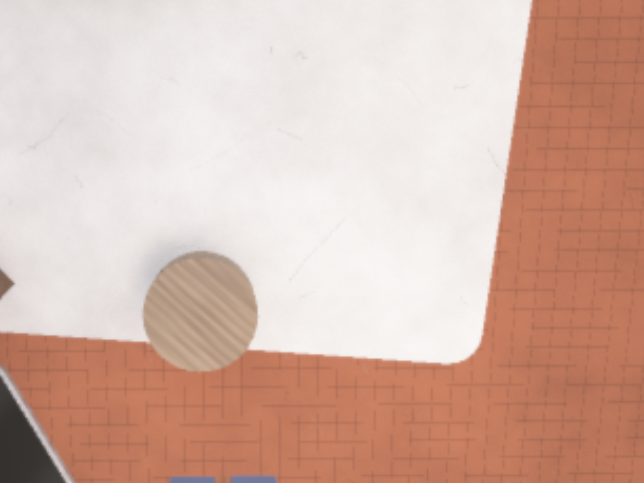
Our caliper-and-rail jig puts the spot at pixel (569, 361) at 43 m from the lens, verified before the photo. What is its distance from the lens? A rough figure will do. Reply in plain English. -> Roughly 43 centimeters. The 43 m figure must have the wrong number or unit.
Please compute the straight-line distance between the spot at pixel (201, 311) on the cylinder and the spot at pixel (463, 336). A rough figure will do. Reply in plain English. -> It comes to 14 centimeters.
